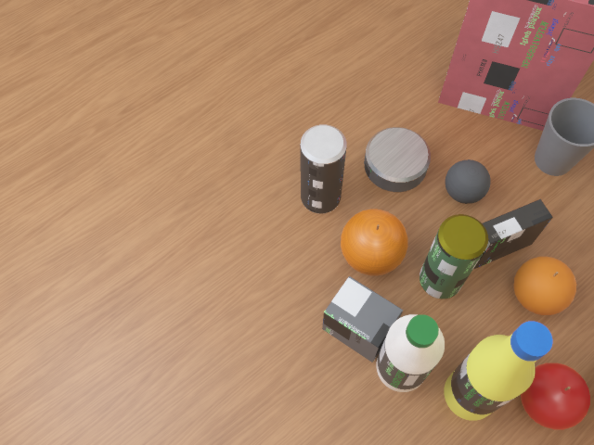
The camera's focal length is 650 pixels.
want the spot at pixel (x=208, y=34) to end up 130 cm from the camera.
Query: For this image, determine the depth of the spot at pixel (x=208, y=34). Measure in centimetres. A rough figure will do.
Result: 99 cm
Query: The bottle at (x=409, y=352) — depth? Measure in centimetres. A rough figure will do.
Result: 65 cm
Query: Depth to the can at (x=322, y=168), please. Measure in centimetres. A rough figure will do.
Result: 75 cm
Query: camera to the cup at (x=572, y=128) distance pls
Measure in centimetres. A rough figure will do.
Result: 86 cm
